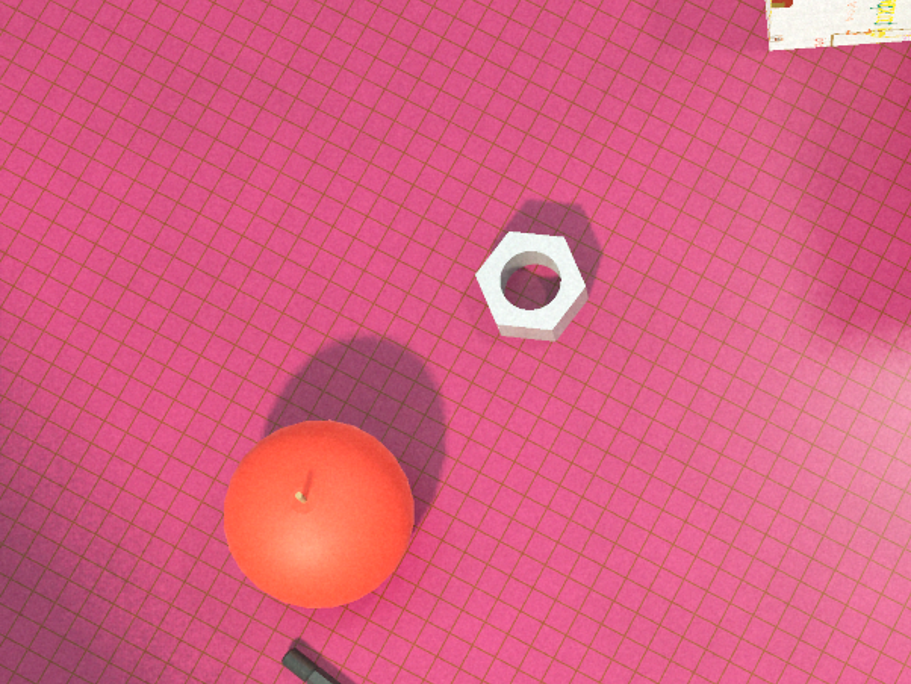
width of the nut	3.7 cm
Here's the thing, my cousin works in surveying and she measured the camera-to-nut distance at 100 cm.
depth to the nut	100 cm
